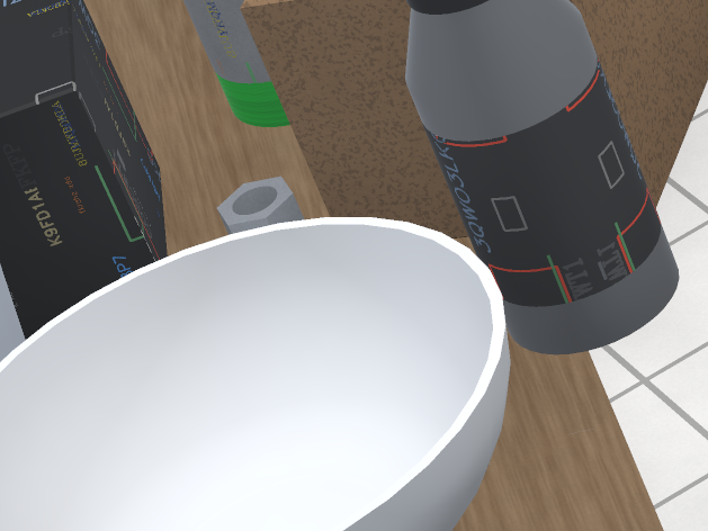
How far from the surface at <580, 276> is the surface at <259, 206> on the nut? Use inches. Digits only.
5.6
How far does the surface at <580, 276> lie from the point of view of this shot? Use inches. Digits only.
40.5
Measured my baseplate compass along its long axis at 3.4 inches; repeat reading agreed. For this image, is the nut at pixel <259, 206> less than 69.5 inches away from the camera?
Yep.
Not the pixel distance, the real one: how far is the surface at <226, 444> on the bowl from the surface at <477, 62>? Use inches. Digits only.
4.7
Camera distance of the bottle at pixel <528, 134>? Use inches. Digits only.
39.7
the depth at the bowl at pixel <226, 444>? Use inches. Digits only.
41.2
